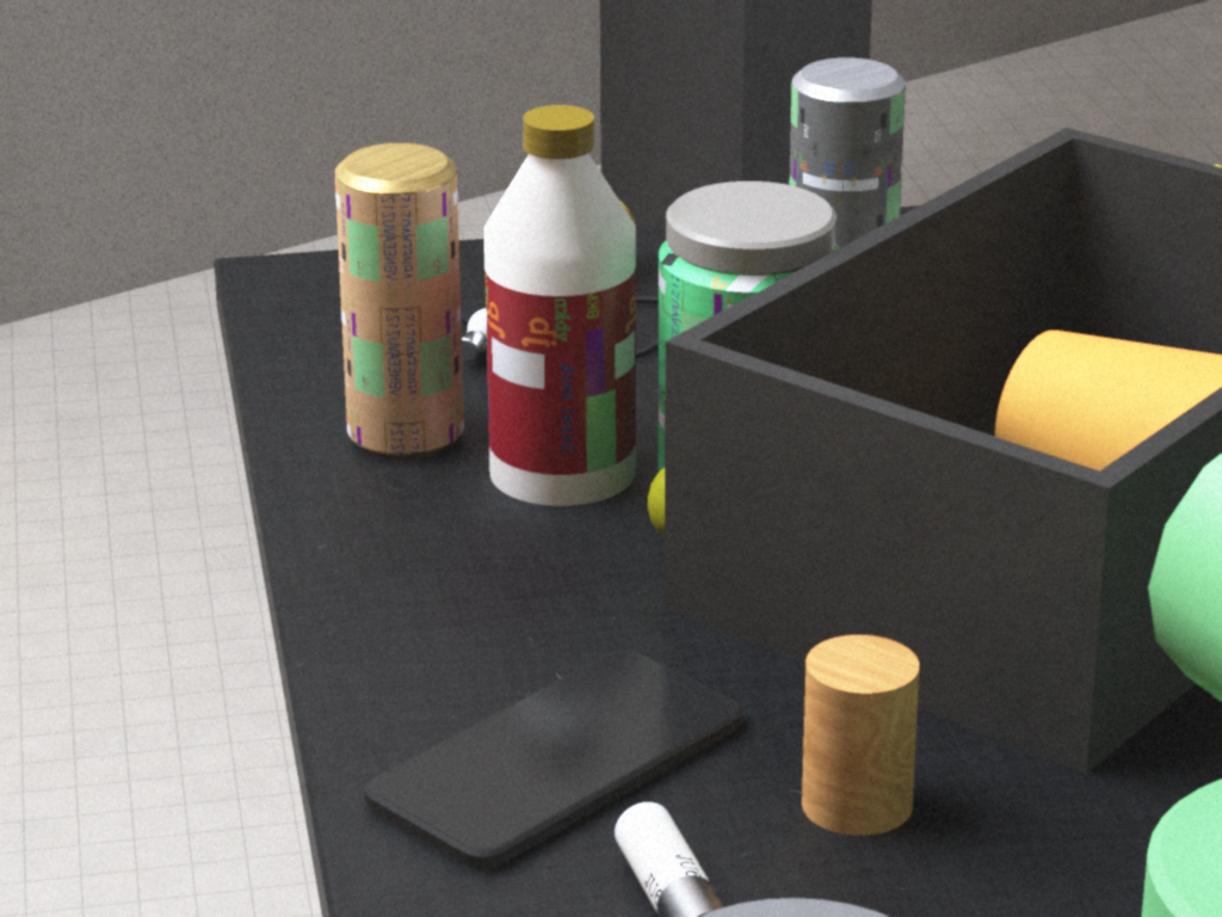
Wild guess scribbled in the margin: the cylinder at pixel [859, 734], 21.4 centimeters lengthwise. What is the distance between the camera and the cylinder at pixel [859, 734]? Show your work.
Physical size: about 7.2 cm
Edge pixels: (857, 835), (863, 635)
Size in pixels = sqrt((863 - 857)^2 + (835 - 635)^2) = 200 px
Focal length: about 3040 px
Distance = focal length * physical size / size in pixels = 3040 * 7.2 / 200 = 109.4 cm
